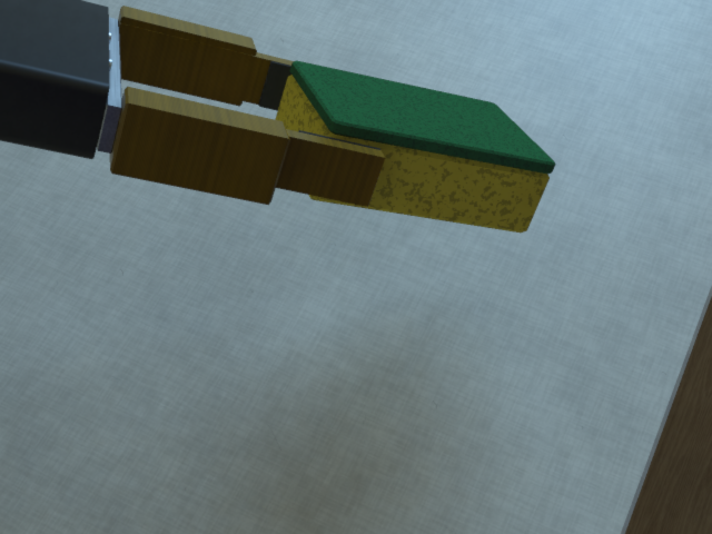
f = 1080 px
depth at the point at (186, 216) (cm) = 61
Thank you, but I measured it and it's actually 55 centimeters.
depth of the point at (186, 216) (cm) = 55
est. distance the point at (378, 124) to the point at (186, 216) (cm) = 17
